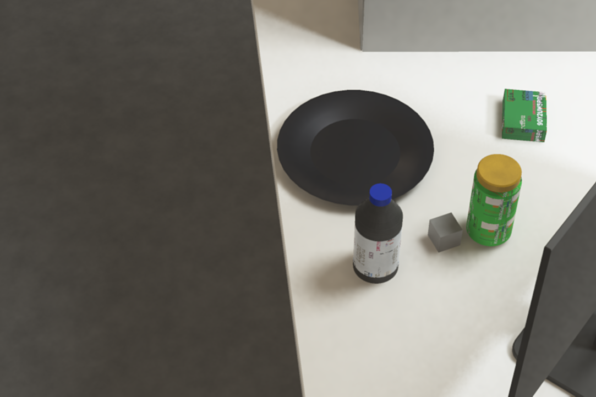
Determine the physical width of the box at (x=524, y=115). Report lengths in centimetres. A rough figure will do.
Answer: 7 centimeters, roughly.
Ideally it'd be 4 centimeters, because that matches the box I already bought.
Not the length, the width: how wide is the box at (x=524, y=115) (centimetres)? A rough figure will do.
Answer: Maybe 7 centimeters.
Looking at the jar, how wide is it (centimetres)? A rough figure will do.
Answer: I'd estimate 7 centimeters.
